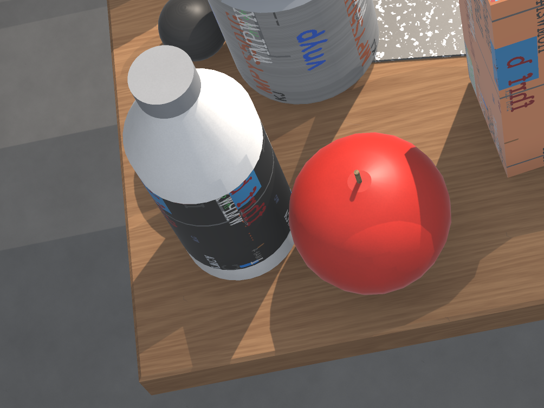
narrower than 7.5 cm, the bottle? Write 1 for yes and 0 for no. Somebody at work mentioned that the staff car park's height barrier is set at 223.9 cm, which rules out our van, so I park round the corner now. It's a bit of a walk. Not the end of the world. 1.
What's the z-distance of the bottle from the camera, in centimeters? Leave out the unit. 63.4
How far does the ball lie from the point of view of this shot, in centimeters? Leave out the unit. 77.3
